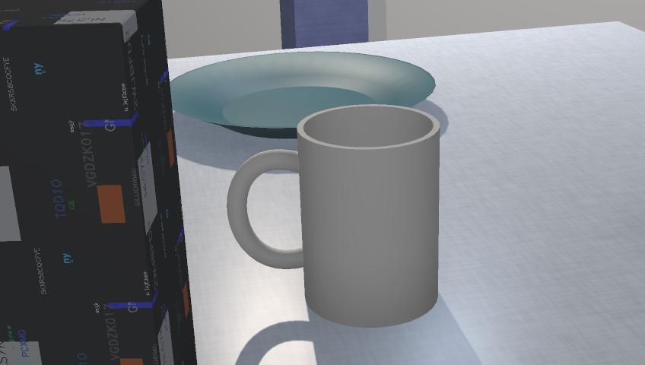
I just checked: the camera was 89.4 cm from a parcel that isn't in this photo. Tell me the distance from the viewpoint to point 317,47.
99.5 cm
